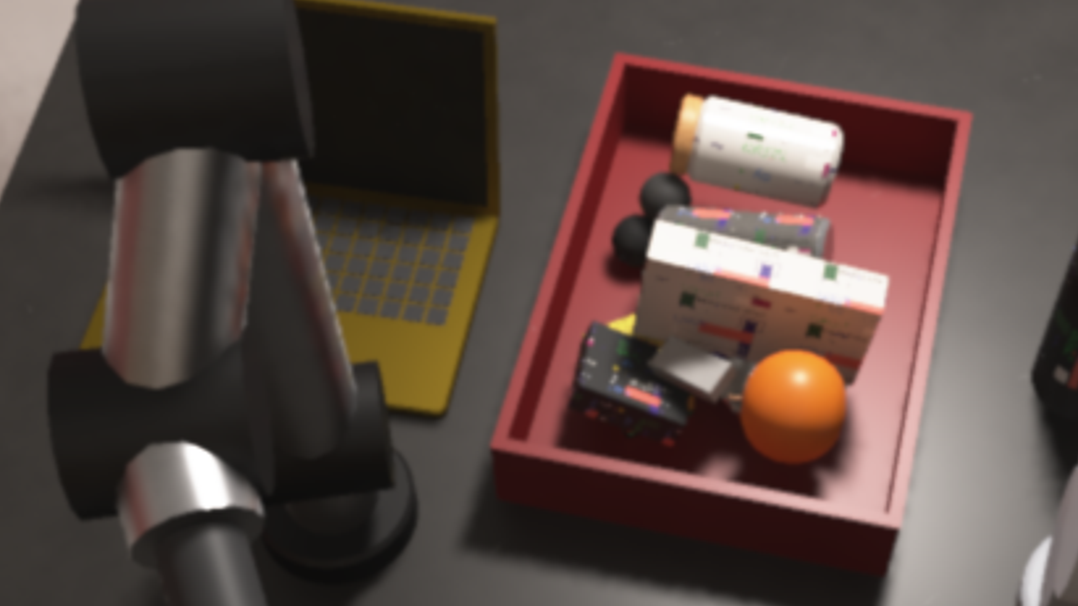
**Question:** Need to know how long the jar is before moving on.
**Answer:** 0.4 ft

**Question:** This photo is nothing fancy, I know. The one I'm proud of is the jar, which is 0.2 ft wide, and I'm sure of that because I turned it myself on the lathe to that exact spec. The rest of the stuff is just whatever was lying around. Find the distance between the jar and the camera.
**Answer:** 4.1 ft

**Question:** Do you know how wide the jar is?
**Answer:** 0.2 ft

